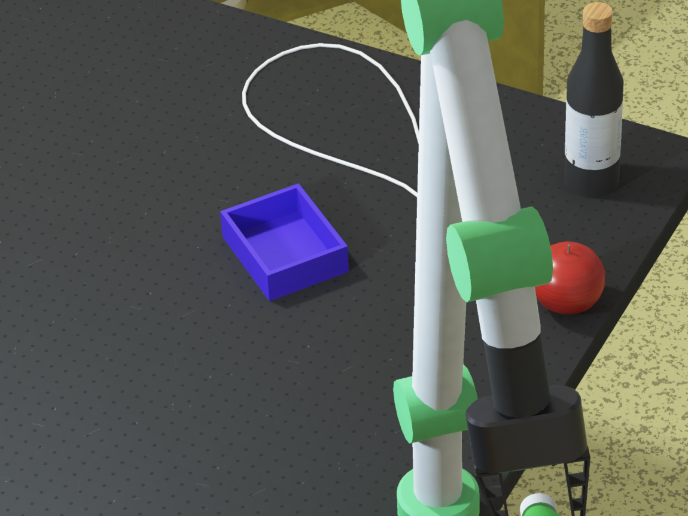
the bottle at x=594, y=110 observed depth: 272 cm
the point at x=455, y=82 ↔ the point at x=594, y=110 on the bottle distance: 78 cm
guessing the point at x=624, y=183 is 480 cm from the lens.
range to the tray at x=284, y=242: 276 cm
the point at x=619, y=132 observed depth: 276 cm
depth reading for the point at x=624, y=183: 282 cm
